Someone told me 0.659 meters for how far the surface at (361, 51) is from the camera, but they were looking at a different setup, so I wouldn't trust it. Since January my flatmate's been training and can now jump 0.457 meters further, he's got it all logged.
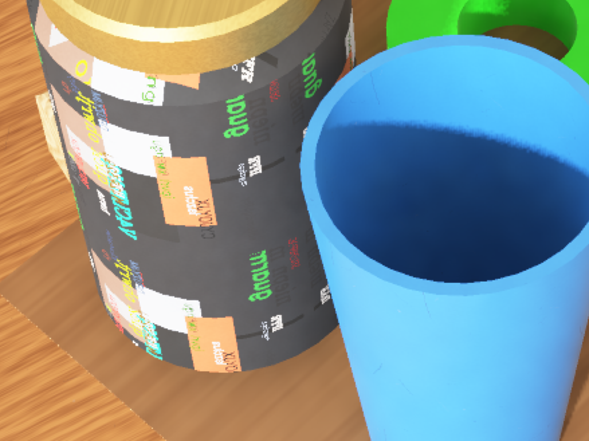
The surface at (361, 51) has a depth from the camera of 0.656 meters.
